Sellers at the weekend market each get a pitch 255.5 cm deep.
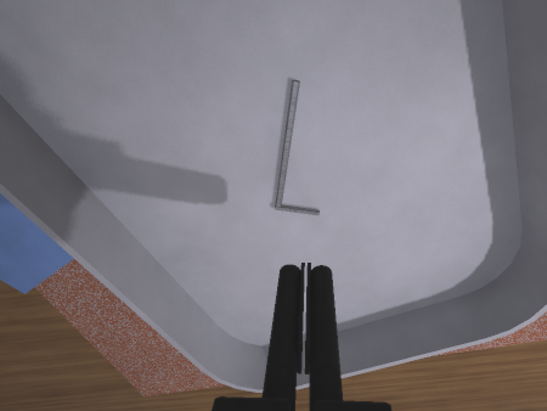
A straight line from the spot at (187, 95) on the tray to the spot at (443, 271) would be 19.9 cm long.
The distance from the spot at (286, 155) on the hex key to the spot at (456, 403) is 33.2 cm.
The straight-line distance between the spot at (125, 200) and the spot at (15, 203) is 4.8 cm.
